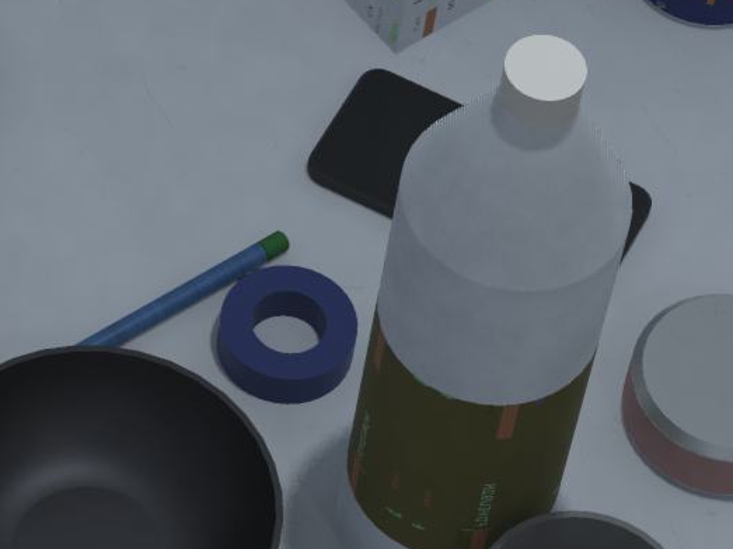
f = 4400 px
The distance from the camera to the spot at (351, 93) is 6.4ft.
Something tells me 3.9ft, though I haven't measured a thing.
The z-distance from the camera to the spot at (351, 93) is 6.4ft.
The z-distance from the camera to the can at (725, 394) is 6.1ft.
